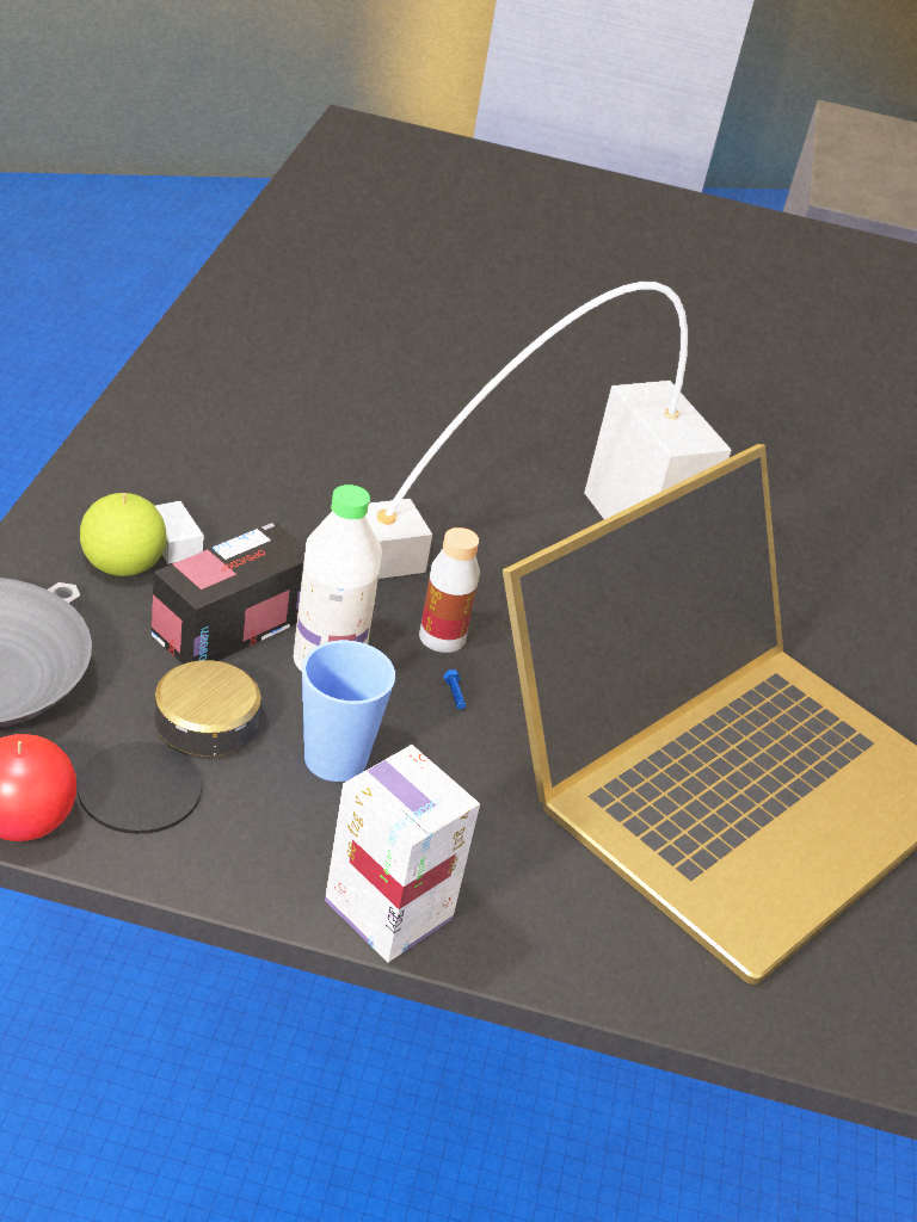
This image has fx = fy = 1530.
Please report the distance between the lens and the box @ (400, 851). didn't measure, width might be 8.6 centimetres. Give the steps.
Physical size ≈ 9.6 cm
Edges: (335, 837), (464, 868)
Size in the image = √((464 - 335)² + (868 - 837)²) = 133 px
Depth = focal length · physical size / size in the image = 1530 · 9.6 / 133 = 110.4 cm
